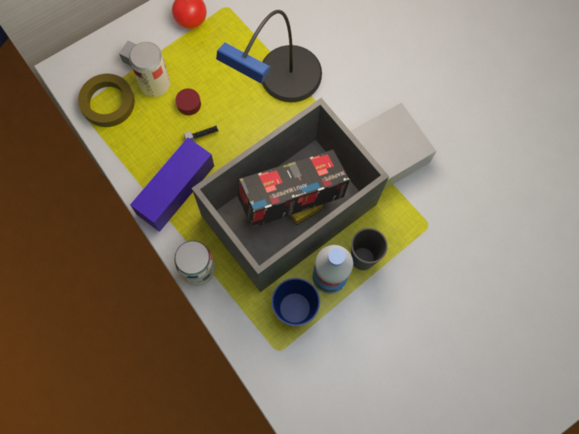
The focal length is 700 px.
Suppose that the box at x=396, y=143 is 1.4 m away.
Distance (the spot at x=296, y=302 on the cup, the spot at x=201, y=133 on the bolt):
0.4 m.
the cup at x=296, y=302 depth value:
1.36 m.
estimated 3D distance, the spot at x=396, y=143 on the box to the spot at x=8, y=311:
1.43 m.
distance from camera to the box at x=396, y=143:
1.4 m.
